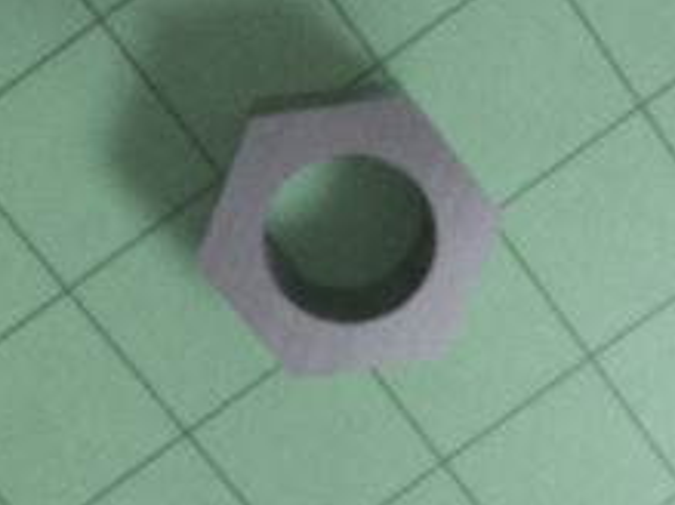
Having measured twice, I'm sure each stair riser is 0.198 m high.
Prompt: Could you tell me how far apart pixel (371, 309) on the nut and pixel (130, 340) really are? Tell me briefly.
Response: Around 0.033 m, point to point.

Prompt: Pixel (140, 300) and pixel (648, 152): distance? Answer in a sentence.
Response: That's roughly 0.069 m.

